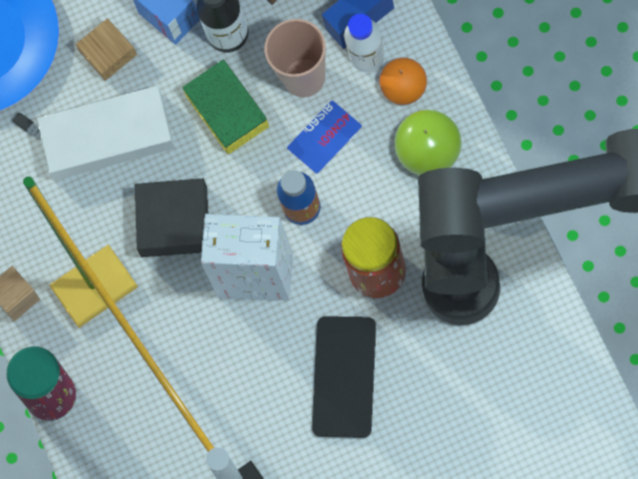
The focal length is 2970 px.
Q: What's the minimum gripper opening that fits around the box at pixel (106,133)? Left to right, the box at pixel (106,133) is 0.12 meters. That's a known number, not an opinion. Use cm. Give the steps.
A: Actual size = 12.0 cm (your figure)
So the width is 12.0 cm.
